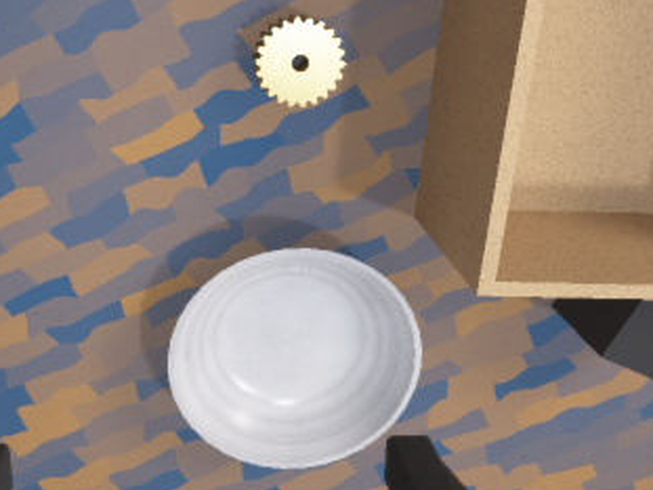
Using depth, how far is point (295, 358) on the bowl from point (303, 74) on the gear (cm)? about 15.3 cm
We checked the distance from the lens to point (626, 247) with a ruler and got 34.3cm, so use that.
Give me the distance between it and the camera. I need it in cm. 34.3 cm
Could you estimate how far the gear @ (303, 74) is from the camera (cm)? about 31.1 cm
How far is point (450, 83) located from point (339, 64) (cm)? about 4.9 cm
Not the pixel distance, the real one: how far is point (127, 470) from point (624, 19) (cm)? about 33.8 cm
